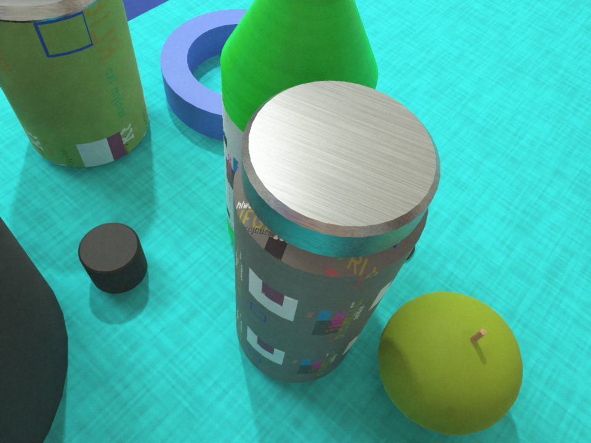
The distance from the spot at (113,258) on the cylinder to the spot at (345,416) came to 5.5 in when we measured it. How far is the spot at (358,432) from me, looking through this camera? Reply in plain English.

The camera sees the spot at (358,432) at a depth of 9.2 in.

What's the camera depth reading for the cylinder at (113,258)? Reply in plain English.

The scene depth at the cylinder at (113,258) is 9.5 in.

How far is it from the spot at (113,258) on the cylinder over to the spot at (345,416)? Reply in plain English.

The vector from the spot at (113,258) on the cylinder to the spot at (345,416) has a length of 5.5 in.

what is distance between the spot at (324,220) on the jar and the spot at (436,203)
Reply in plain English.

The 3D distance between the spot at (324,220) on the jar and the spot at (436,203) comes to 8.2 in.

